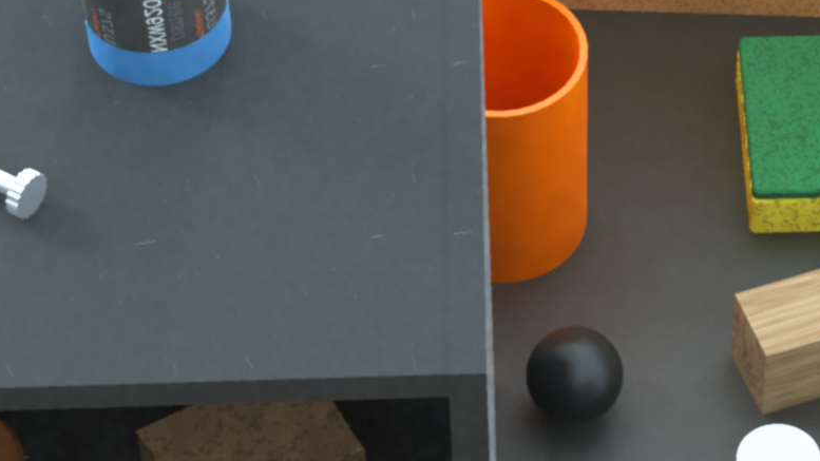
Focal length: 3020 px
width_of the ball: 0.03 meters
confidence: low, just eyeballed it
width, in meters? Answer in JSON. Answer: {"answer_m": 0.04}
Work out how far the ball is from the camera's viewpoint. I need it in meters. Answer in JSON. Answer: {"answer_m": 1.21}
